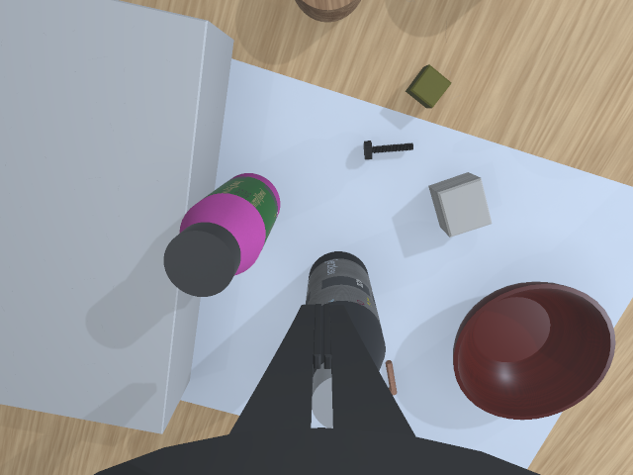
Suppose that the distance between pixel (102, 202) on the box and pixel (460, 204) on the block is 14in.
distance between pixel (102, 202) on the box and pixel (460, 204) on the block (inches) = 14
